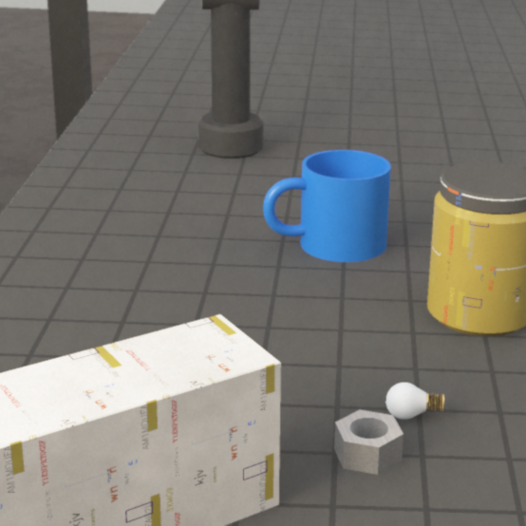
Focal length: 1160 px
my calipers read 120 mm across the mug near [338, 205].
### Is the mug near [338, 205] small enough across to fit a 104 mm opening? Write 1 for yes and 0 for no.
0

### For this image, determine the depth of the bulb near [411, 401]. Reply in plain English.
The bulb near [411, 401] has a depth from the camera of 861 mm.

